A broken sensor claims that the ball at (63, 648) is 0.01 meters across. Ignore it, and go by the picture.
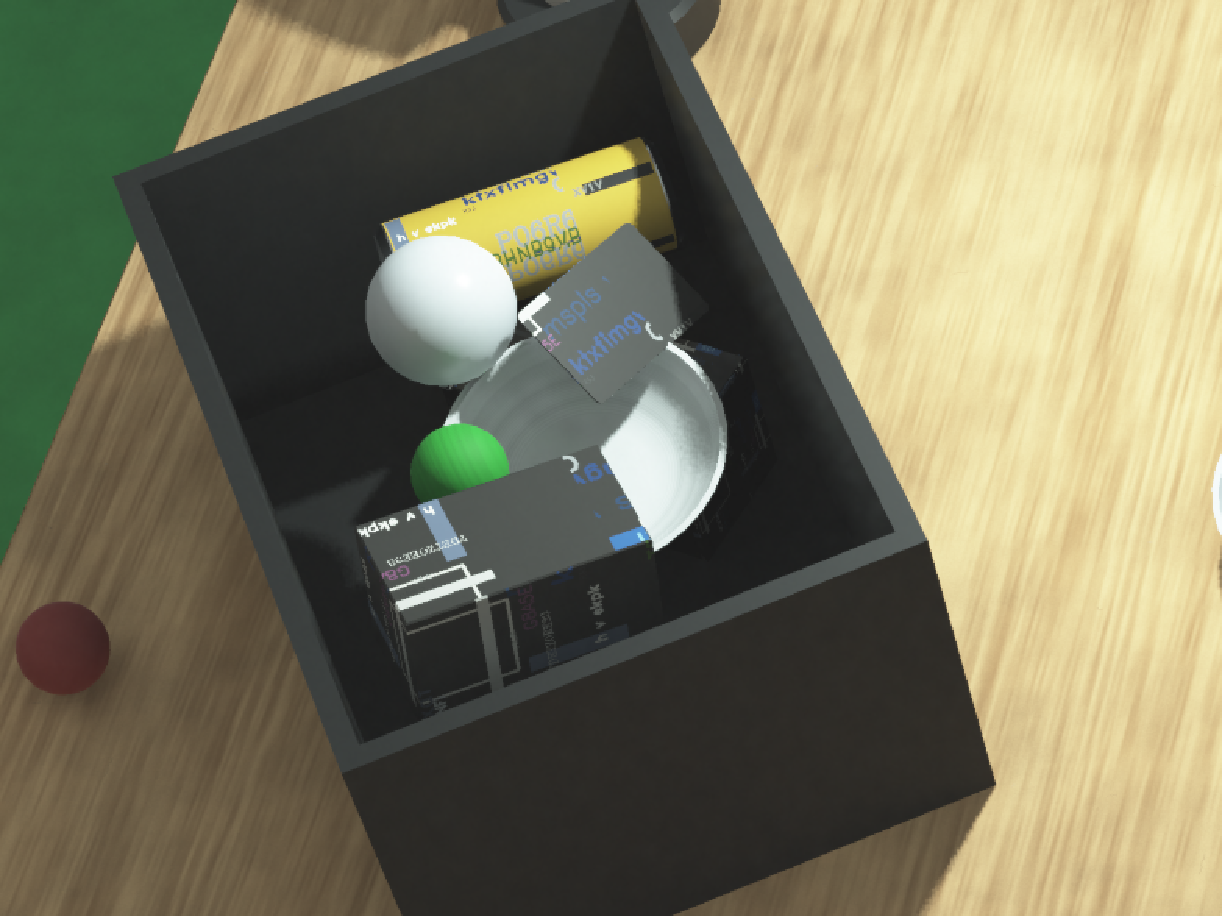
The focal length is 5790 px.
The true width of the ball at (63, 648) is 0.04 meters.
